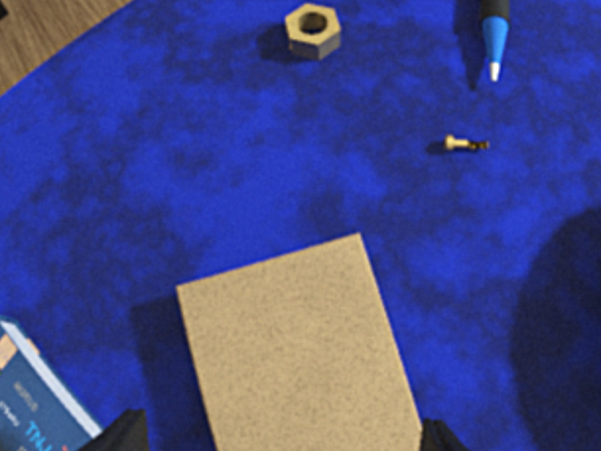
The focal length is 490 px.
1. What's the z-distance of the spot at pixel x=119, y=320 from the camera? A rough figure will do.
Approximately 21 cm.
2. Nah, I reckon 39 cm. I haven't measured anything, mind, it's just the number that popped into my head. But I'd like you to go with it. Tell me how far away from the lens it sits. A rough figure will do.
The camera is 21 cm from the spot at pixel x=119, y=320.
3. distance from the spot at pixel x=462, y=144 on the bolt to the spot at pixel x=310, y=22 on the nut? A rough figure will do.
Close to 10 cm.
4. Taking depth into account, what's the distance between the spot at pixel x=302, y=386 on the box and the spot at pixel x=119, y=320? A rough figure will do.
It comes to 9 cm.
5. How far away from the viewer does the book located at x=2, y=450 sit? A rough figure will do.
I'd estimate 17 cm.
